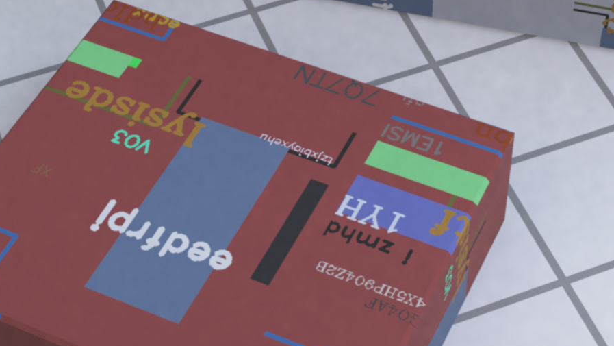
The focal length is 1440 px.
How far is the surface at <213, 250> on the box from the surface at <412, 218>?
Close to 34 millimeters.

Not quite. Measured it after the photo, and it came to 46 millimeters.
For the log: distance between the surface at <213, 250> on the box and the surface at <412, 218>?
Using the given value, 46 millimeters.

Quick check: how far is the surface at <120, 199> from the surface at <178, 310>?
I get 35 millimeters.

